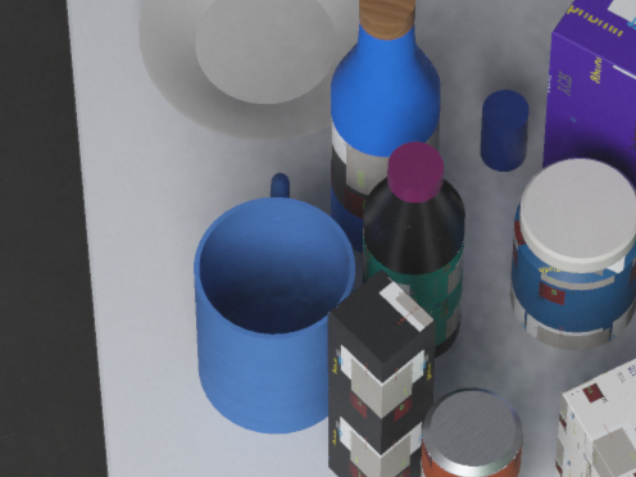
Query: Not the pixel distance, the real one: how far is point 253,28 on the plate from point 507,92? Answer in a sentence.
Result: The Euclidean distance from point 253,28 on the plate to point 507,92 measures 0.16m.
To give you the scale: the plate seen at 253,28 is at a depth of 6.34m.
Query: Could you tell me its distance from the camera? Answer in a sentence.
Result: Along the camera's viewing axis, the plate seen at 253,28 is 6.34m out.
